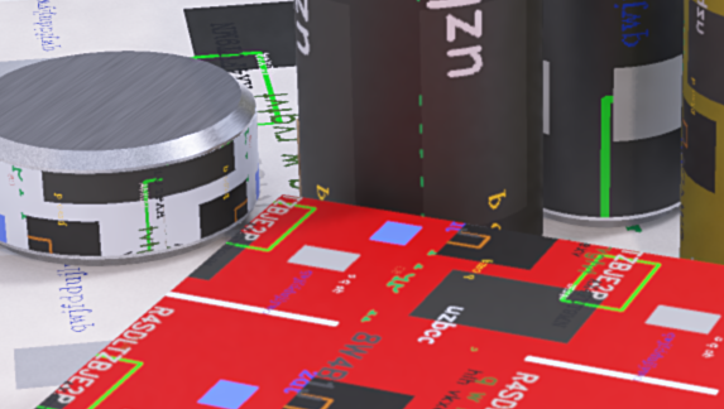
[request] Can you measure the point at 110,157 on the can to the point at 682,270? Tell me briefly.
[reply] That's roughly 20.4 cm.
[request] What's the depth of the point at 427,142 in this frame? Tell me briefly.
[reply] The point at 427,142 sits about 66.1 cm away.
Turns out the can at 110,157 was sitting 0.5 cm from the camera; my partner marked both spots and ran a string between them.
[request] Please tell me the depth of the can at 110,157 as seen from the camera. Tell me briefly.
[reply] It looks closer to 77 cm, so I'd double-check that 0.5 cm.
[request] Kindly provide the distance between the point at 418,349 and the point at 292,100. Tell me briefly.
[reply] It's about 30.9 cm.
